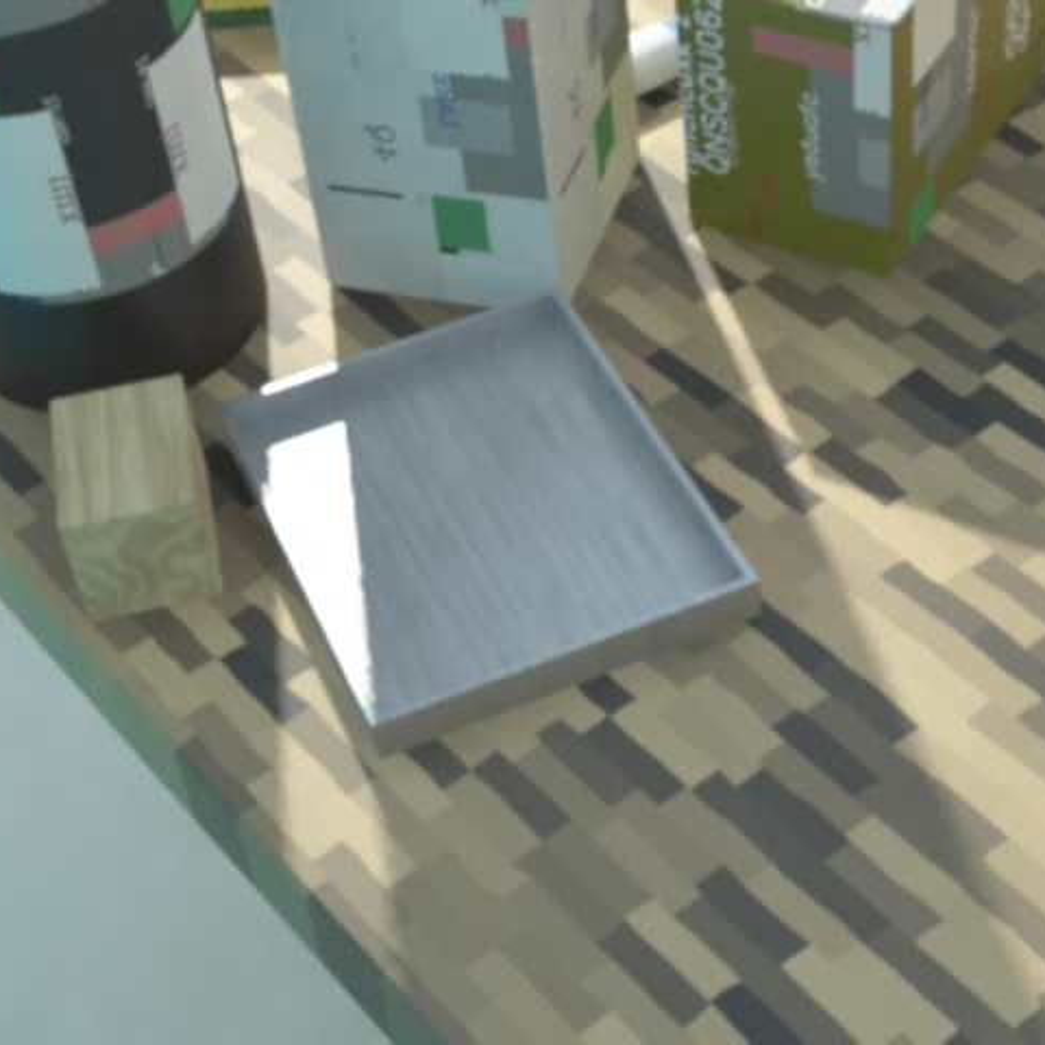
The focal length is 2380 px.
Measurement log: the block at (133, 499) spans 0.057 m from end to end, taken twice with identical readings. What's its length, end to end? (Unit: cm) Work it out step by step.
Physical span ≈ 5.7 cm (from the question)
There's nothing to calculate: the length is 5.7 cm.
